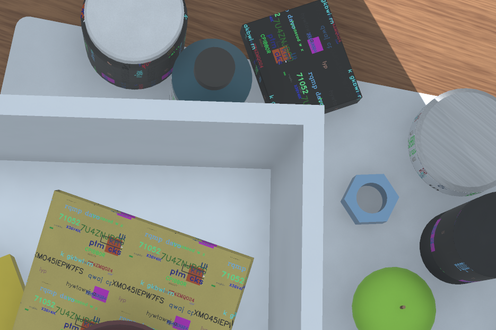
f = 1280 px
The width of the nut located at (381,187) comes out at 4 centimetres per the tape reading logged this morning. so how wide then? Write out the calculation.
True span = 4.0 cm, as given
So the width is 4.0 cm.
